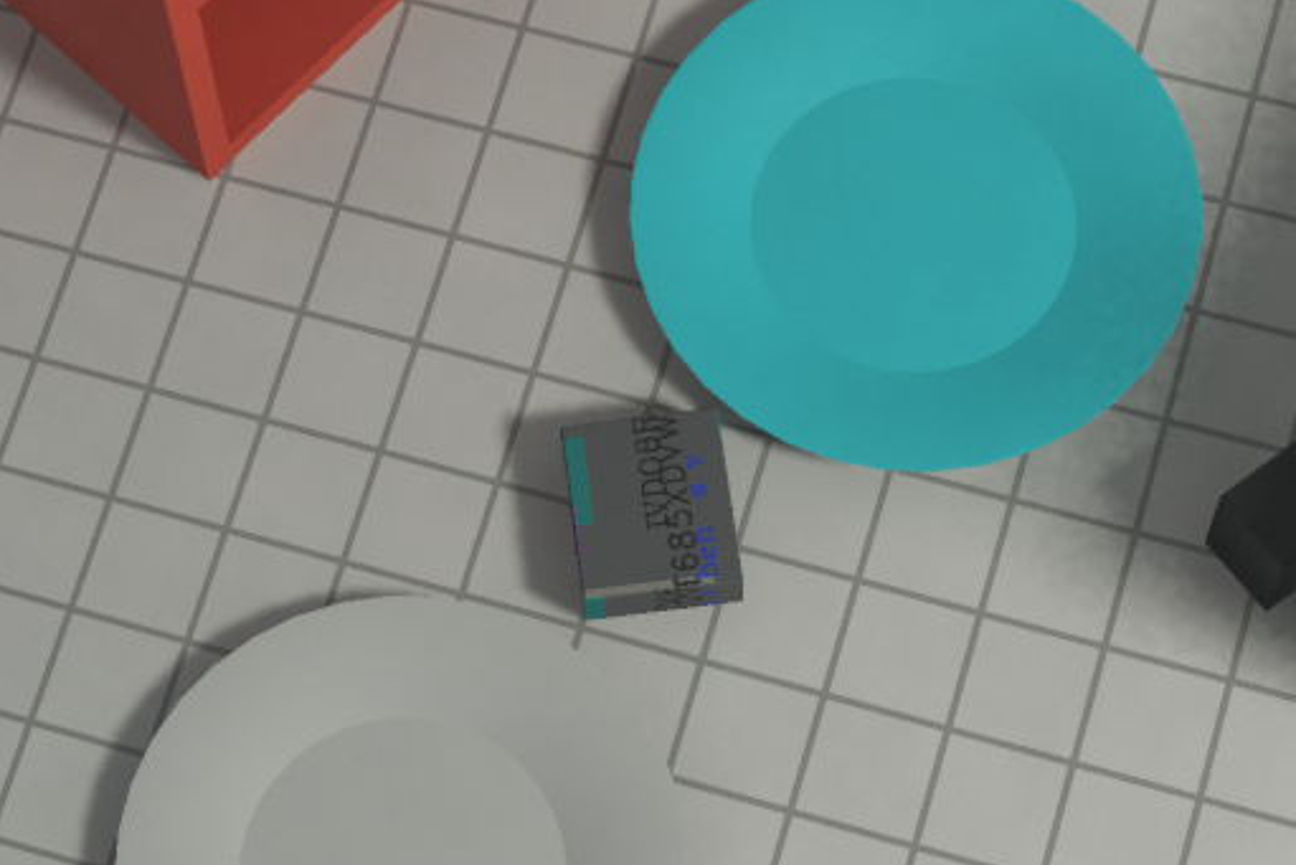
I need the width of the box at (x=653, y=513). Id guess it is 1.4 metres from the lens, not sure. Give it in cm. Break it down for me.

Distance ~ 177.8 cm
Edge pixels: (574, 524), (730, 503)
Span in pixels = sqrt((730 - 574)**2 + (524 - 503)**2) = 157 px
Focal length ~ 4200 px
Physical span = distance * span in pixels / focal length = 177.8 * 157 / 4200 = 6.6 cm
